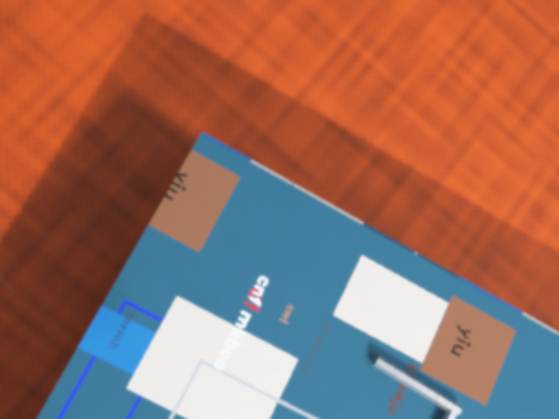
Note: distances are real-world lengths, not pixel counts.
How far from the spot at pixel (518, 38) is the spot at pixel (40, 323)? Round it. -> approximately 19 centimetres
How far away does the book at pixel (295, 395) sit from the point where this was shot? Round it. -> approximately 18 centimetres
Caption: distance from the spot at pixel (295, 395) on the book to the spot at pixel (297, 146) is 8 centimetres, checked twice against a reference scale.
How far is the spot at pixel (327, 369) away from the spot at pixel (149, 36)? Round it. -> approximately 12 centimetres
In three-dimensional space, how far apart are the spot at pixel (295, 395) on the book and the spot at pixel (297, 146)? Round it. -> 8 centimetres
